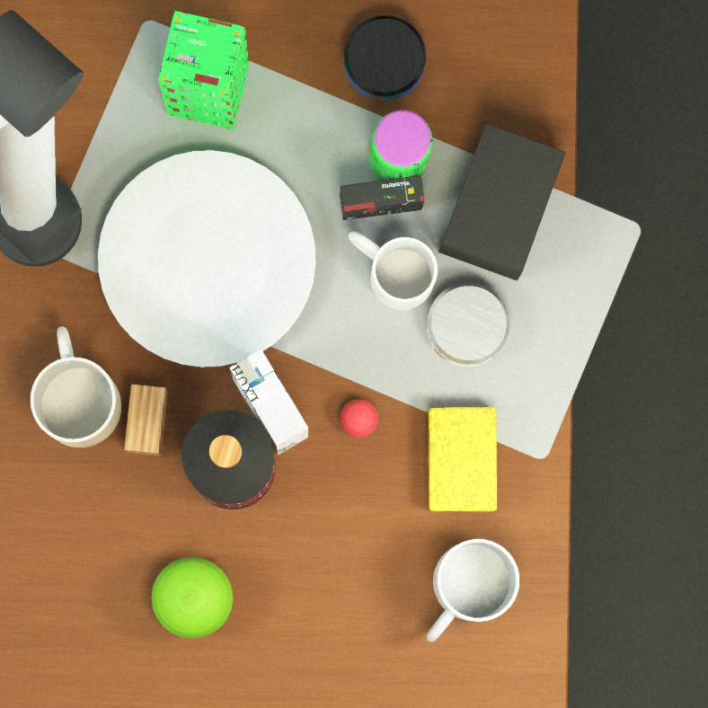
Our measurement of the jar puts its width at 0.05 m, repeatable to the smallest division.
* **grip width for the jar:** 0.05 m
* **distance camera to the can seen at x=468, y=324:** 2.67 m
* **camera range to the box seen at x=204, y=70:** 2.53 m
